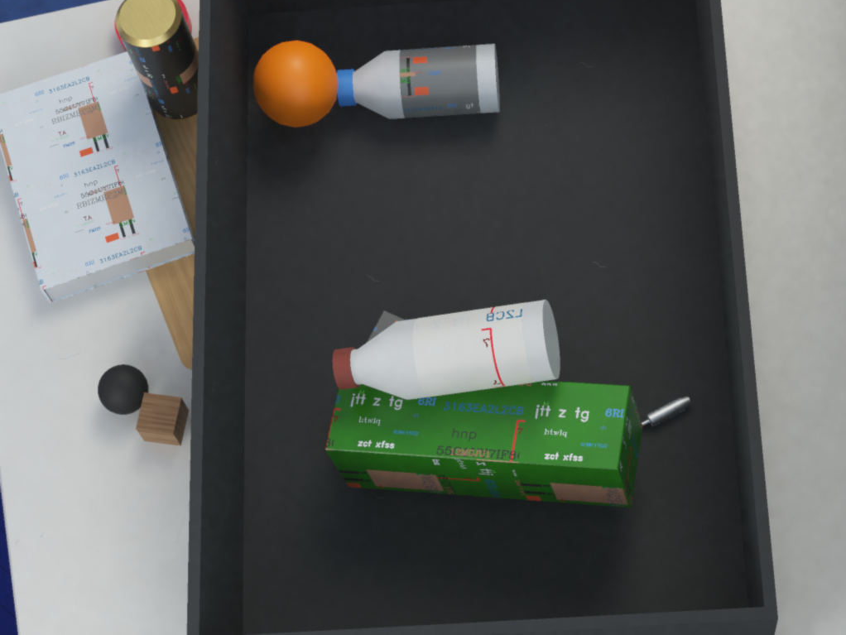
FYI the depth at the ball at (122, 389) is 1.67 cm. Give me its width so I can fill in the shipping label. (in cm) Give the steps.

1.67 cm can't be right, so I'll go by the picture.
Distance ≈ 166.8 cm
Endpoints: (100, 378), (142, 399)
Size in the image = √((142 − 100)² + (399 − 378)²) = 47 px
Focal length ≈ 2130 px
Physical size = distance × size in the image ÷ focal length = 166.8 × 47 ÷ 2130 = 3.7 cm
